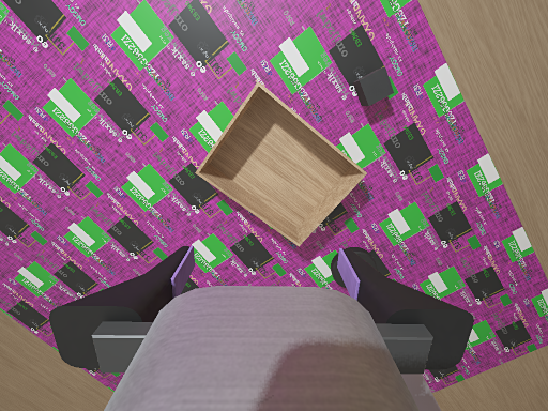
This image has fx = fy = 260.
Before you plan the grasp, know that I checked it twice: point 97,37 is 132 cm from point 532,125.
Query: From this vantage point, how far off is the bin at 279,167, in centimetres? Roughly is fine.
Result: Around 39 cm
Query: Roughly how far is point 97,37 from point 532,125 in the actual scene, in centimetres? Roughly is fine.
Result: 132 cm
